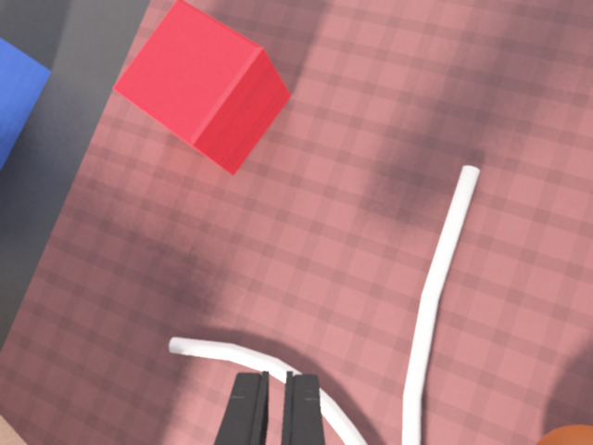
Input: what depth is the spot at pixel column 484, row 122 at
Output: 157 mm
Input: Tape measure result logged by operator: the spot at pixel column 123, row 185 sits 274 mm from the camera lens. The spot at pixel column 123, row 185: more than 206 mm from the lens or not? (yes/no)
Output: yes
